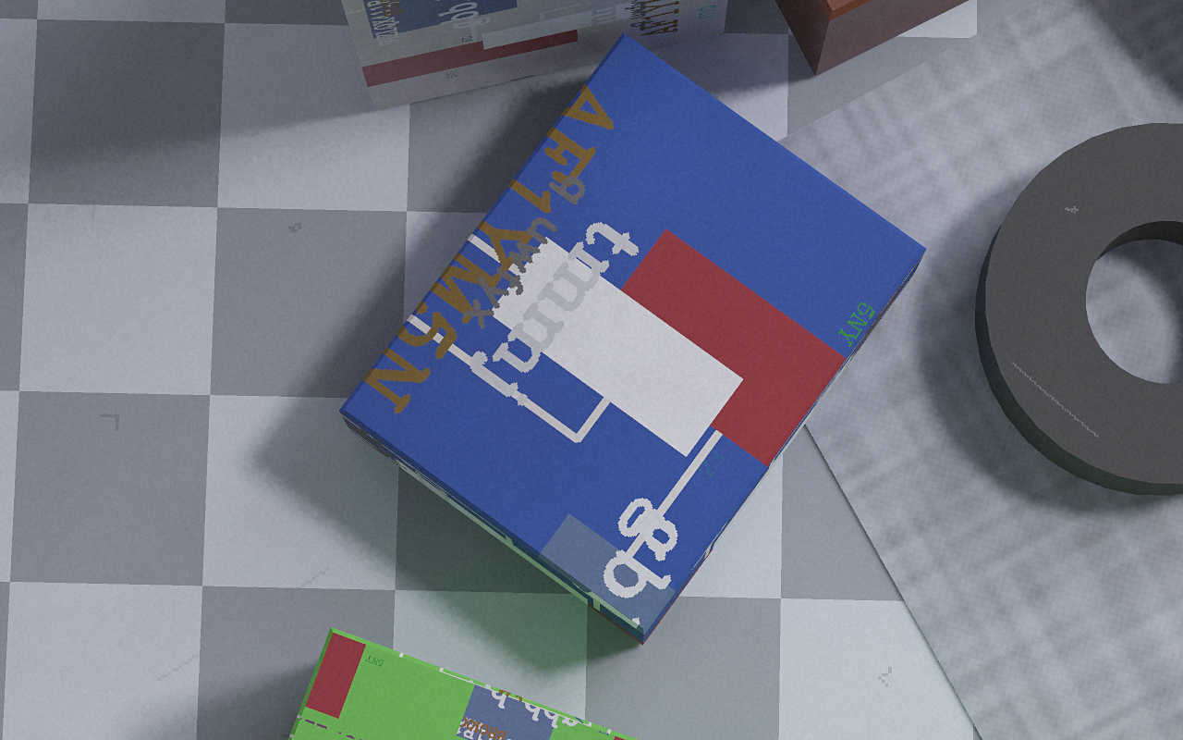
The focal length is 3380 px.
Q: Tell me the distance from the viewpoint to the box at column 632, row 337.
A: ~642 mm
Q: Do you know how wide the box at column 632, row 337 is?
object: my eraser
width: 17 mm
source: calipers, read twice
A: ~73 mm
